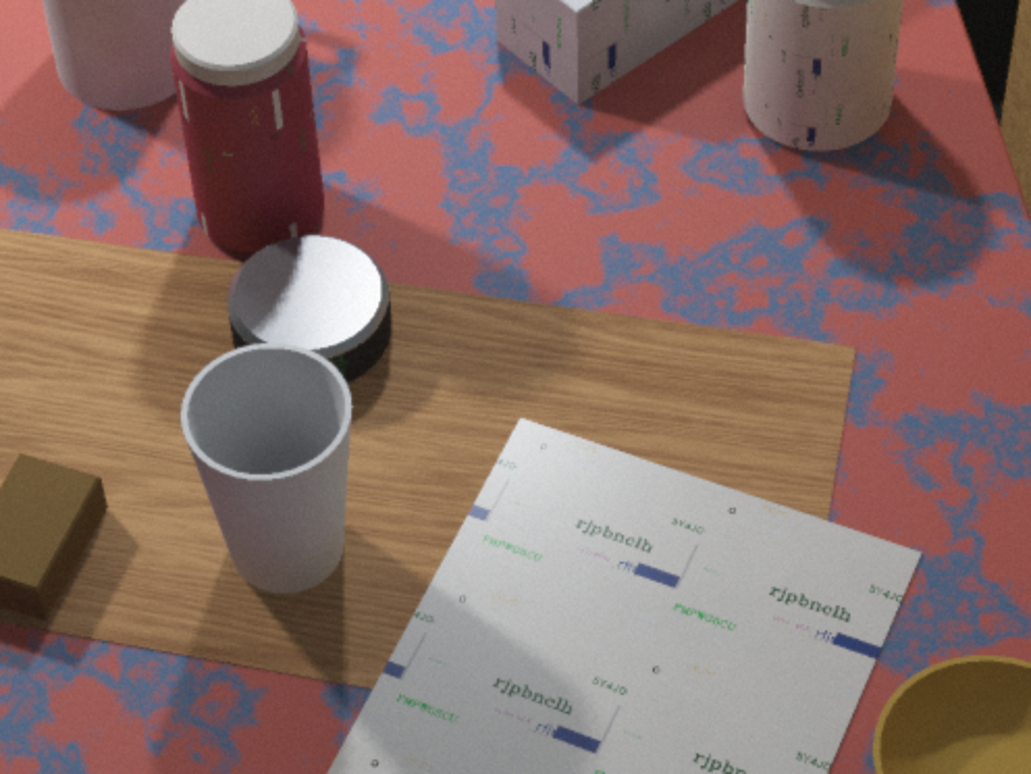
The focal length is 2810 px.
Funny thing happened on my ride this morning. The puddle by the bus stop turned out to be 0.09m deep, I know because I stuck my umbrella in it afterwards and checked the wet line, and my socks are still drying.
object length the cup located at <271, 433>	0.13m.
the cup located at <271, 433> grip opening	0.07m.
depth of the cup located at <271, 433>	1.39m.
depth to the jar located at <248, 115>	1.45m.
